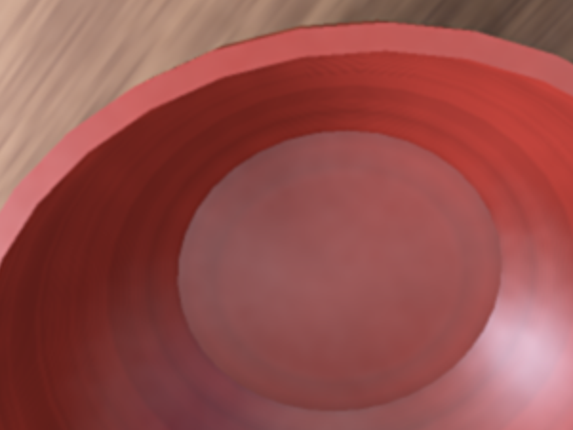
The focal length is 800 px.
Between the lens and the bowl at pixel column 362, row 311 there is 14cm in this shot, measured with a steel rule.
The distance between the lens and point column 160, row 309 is 13.6cm.
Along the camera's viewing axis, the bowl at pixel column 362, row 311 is 14cm out.
